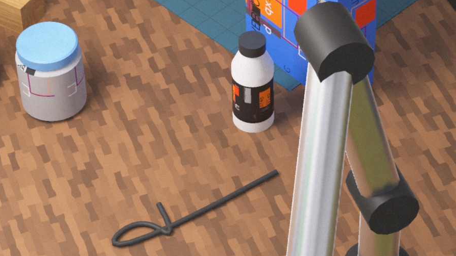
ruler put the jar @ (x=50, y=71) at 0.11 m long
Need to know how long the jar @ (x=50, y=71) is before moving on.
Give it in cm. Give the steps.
Physical size: about 11.0 cm, as given
So the length is 11.0 cm.
